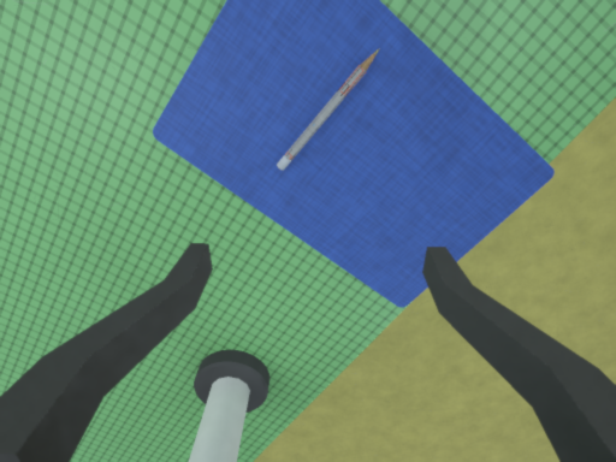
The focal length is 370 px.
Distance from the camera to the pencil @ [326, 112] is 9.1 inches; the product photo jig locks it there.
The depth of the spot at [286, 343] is 12.9 inches.
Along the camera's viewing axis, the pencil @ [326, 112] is 9.1 inches out.
